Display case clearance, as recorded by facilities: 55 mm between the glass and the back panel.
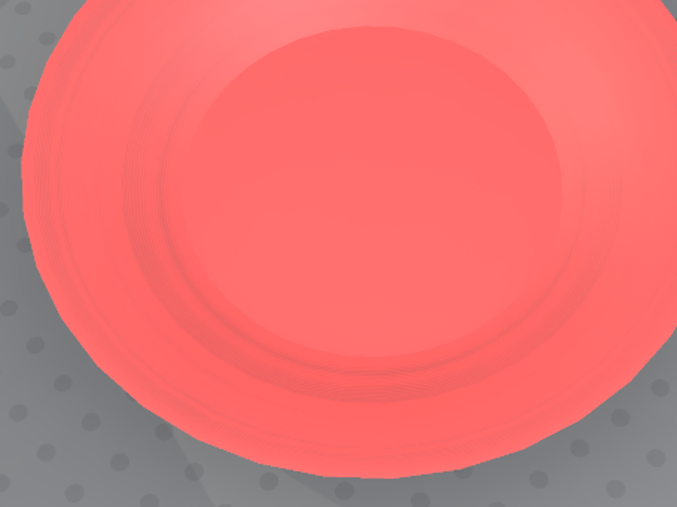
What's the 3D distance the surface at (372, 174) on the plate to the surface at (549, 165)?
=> 48 mm
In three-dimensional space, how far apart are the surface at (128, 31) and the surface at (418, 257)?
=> 101 mm
